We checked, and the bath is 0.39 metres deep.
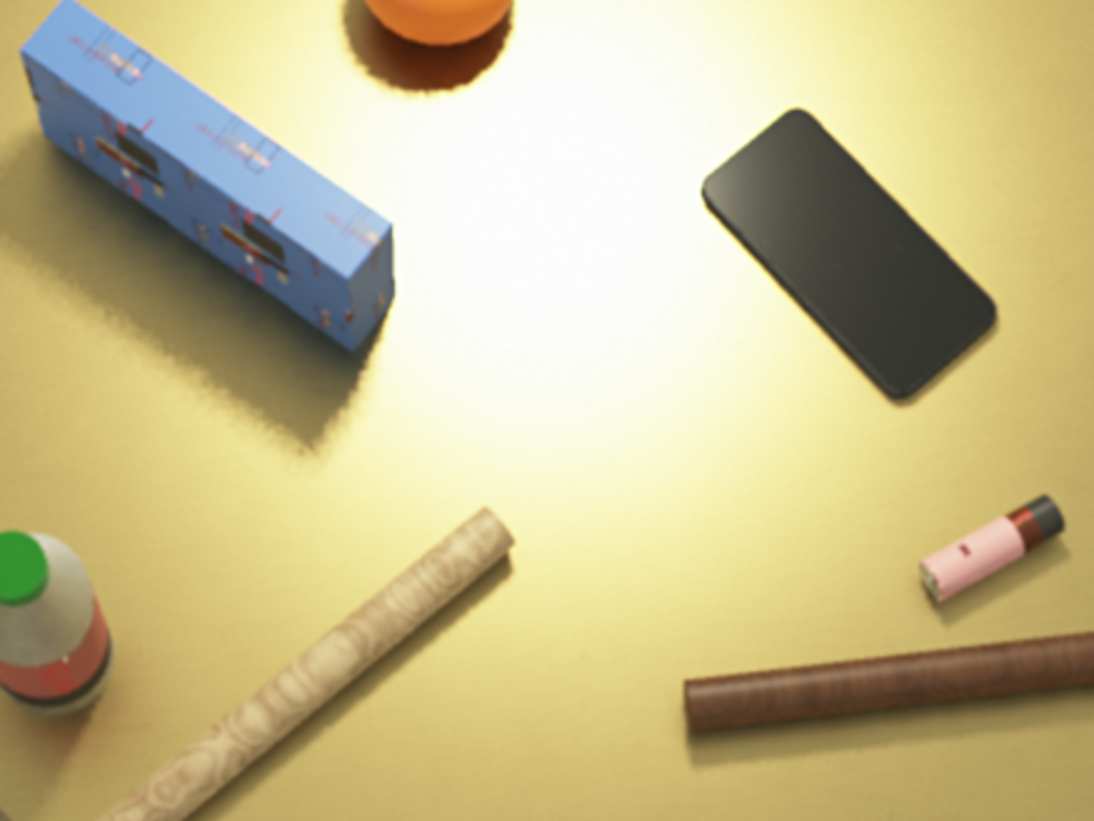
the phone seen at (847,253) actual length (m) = 0.15
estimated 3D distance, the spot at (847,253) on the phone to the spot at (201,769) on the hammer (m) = 0.41
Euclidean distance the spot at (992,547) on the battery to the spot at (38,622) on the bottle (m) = 0.45
